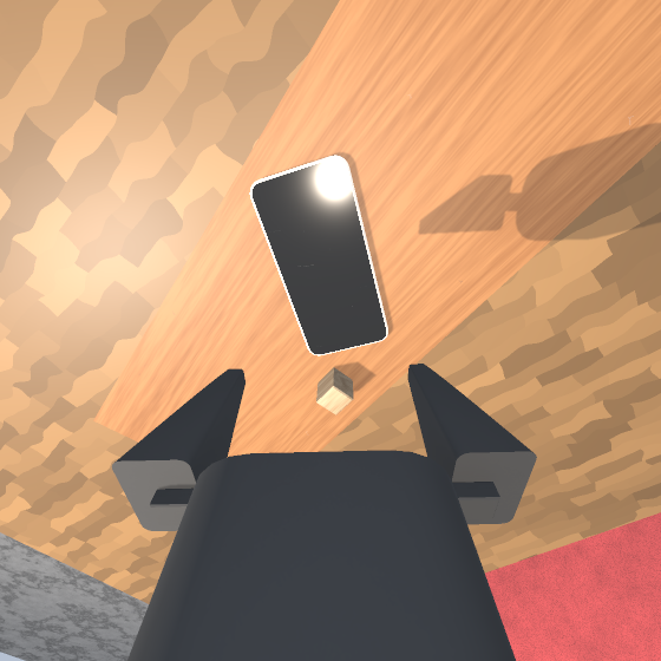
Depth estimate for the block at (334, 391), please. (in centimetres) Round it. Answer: 31
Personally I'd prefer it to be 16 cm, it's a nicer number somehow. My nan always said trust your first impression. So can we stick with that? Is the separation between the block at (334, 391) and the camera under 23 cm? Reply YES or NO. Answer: NO
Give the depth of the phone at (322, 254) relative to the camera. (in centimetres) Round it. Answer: 28
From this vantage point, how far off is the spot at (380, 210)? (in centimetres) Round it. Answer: 27
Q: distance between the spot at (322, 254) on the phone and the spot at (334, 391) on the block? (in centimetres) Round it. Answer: 12
